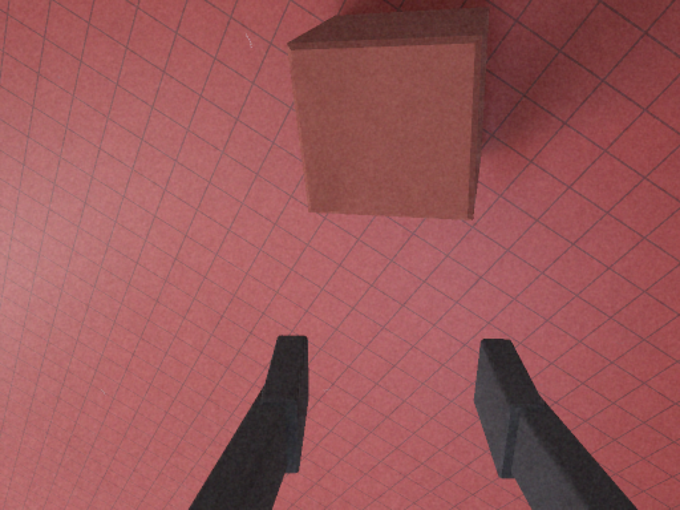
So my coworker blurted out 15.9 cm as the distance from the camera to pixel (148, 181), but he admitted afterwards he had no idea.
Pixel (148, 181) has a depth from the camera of 19.9 cm.
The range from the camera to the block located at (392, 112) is 11.7 cm.
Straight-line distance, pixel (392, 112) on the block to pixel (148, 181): 11.7 cm.
